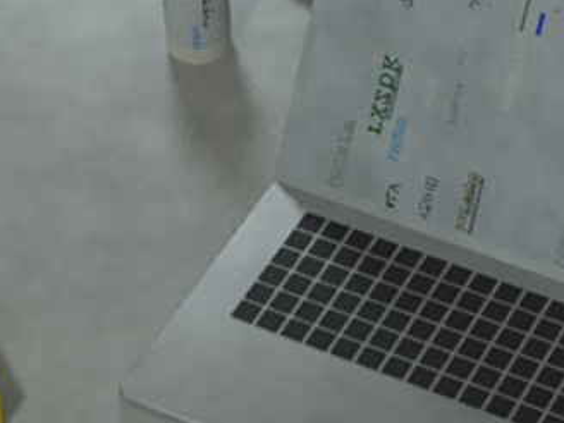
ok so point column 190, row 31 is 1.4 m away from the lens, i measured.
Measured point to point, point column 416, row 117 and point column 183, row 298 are 0.15 m apart.
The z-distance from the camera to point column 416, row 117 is 1.29 m.
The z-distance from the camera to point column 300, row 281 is 1.28 m.
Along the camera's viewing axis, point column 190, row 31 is 1.4 m out.
